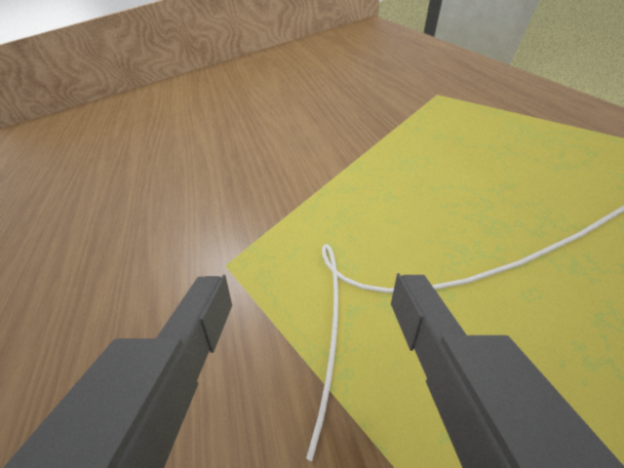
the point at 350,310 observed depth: 7.9 in
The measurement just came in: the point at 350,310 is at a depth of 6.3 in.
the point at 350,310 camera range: 6.3 in
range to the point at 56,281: 8.5 in
